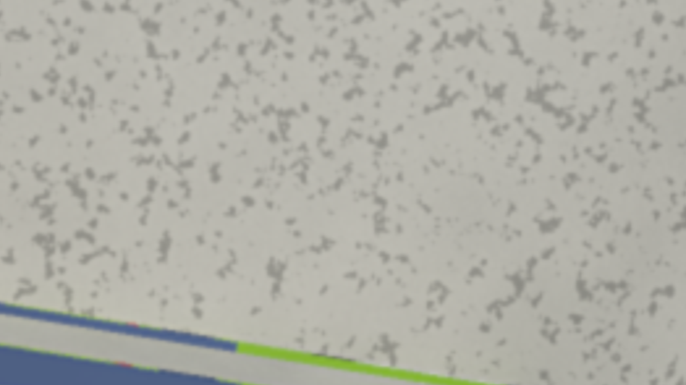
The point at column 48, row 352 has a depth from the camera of 21.6 cm.
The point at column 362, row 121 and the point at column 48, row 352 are 7 cm apart.
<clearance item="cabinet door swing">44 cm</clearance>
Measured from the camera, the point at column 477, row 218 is 24.6 cm away.
